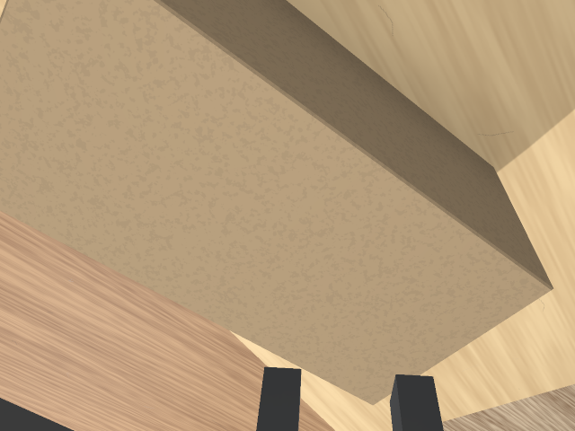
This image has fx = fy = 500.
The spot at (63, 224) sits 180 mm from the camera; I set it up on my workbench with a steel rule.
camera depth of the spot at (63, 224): 180 mm
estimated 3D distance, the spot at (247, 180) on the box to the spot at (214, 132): 19 mm
